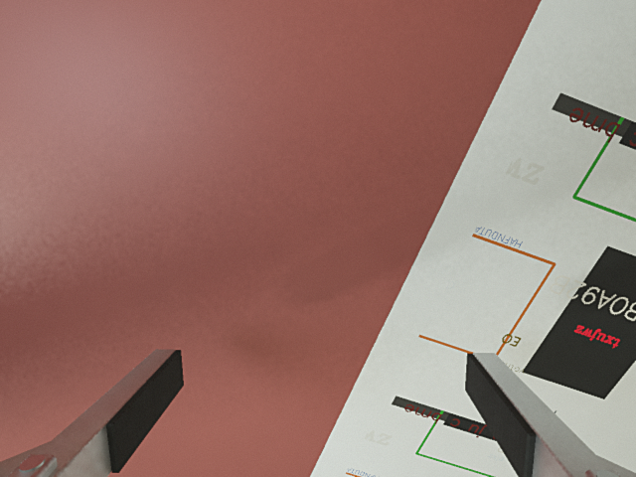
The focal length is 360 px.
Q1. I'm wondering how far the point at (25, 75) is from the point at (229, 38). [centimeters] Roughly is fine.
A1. 8

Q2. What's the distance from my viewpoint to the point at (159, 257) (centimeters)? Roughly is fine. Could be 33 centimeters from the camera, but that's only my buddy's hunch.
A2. 16

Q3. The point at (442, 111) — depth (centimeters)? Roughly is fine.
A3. 13

